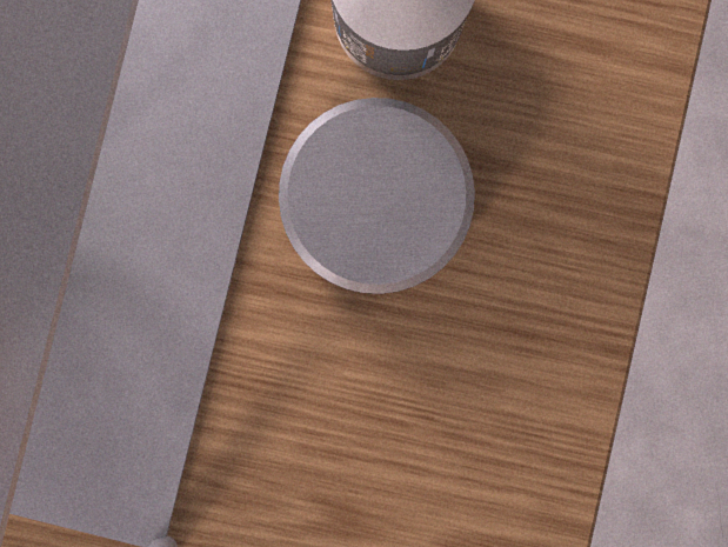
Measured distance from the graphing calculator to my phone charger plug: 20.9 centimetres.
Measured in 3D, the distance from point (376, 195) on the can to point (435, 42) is 7.8 centimetres.
